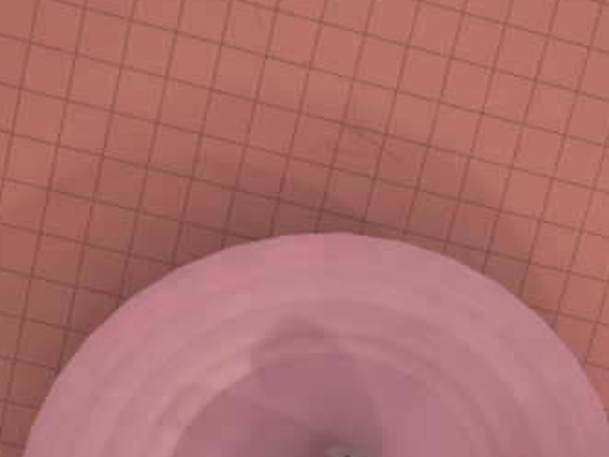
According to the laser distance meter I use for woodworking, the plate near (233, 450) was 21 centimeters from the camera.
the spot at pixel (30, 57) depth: 20.7 centimeters.
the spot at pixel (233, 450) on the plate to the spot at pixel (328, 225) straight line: 7.8 centimeters.
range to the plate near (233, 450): 21 centimeters.
